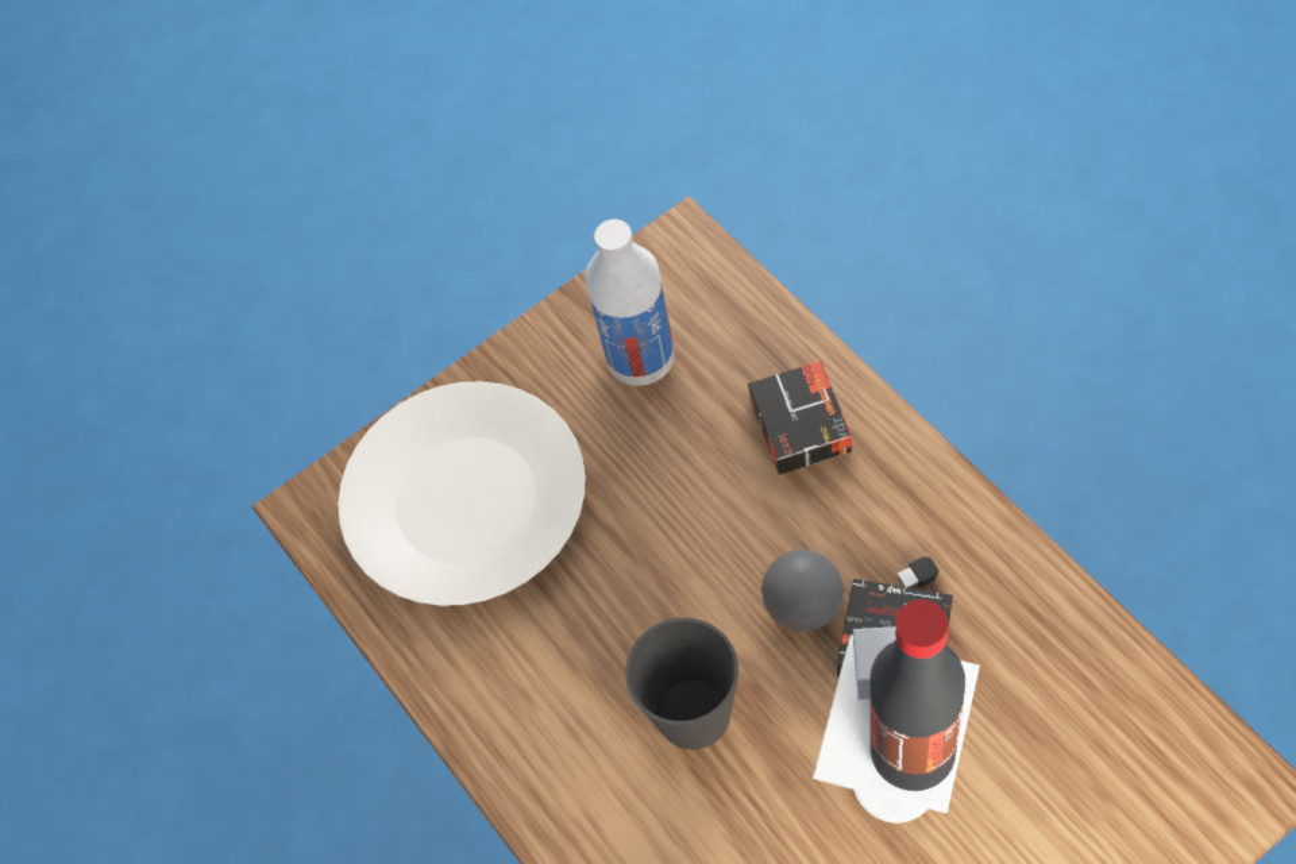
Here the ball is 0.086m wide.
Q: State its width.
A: 0.086m wide.
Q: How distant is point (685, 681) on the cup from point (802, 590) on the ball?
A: I get 0.168m.
